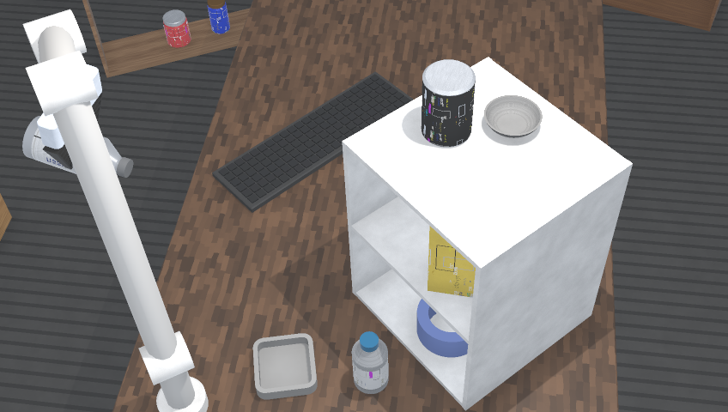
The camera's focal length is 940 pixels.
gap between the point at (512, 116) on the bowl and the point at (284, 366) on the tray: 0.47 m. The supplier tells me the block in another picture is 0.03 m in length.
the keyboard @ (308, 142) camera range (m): 1.58
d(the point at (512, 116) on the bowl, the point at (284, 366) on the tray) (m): 0.47
